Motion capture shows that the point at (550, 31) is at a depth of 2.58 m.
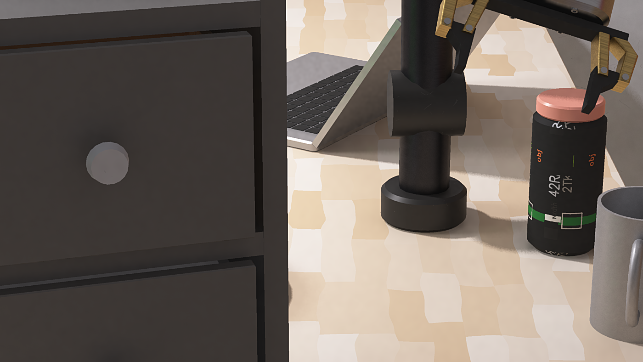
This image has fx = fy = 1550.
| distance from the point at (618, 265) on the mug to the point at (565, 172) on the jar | 0.18 m |
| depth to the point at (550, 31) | 2.58 m |
